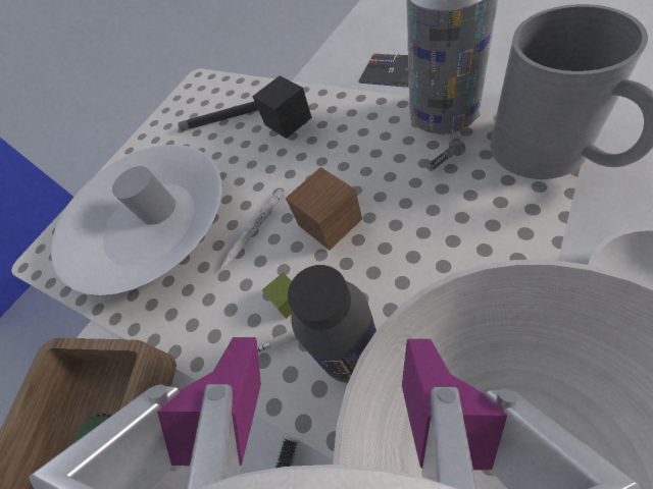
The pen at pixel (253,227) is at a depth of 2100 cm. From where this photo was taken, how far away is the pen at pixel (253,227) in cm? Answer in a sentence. It looks closer to 33.9 cm, so I'd double-check that 2100 cm.
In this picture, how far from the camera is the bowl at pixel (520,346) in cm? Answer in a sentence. It's 22.9 cm away.
